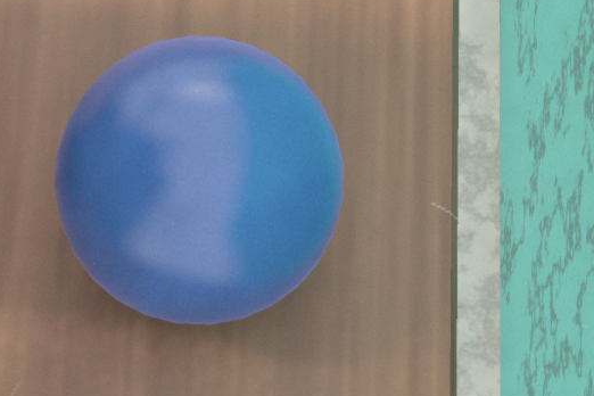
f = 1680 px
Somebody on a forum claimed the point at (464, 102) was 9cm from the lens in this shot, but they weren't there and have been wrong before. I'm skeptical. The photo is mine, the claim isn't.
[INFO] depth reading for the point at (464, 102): 125cm.
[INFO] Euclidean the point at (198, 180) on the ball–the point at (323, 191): 3cm.
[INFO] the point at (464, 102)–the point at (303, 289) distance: 84cm.
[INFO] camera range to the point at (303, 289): 42cm.
